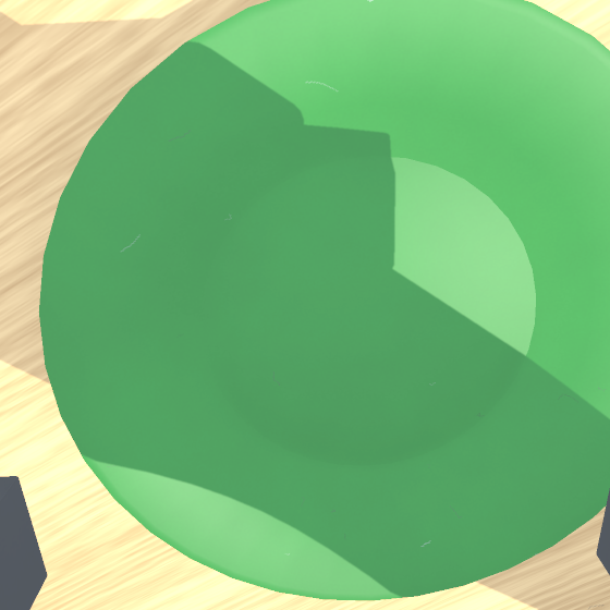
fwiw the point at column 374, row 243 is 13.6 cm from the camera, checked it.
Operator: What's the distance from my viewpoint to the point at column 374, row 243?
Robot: 13.6 cm.
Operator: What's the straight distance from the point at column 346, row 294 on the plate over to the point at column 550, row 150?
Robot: 5.8 cm.
